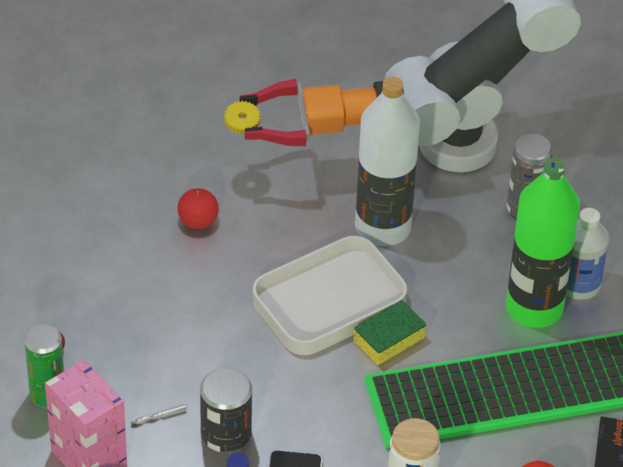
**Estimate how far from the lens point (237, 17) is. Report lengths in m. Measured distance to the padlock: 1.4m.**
4.2m

